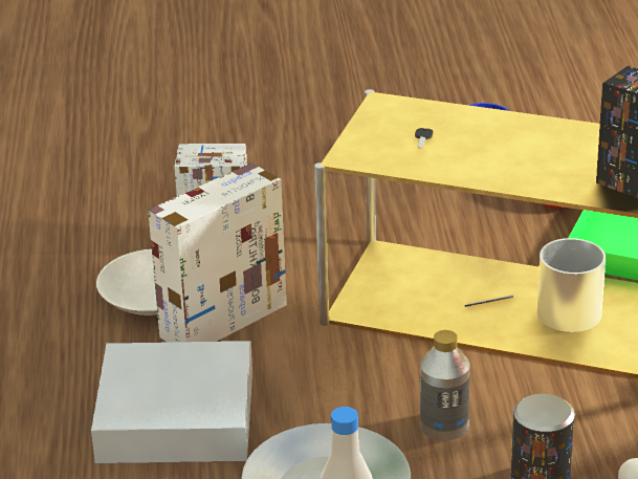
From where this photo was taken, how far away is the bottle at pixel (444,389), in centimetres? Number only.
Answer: 234
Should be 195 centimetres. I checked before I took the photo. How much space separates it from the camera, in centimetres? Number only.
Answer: 195
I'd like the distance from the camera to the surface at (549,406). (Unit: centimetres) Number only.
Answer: 188
